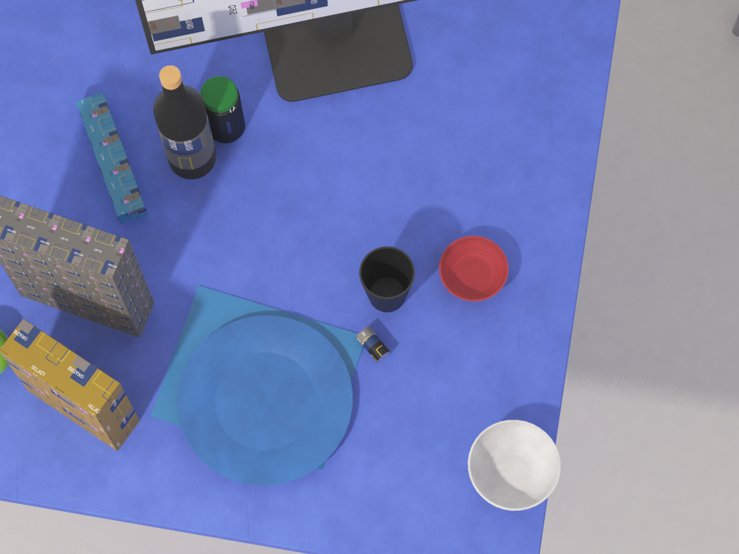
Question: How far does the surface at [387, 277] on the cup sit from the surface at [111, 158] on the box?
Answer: 46 cm.

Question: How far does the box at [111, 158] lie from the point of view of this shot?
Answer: 284 cm.

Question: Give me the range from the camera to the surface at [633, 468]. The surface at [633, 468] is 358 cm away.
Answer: 358 cm.

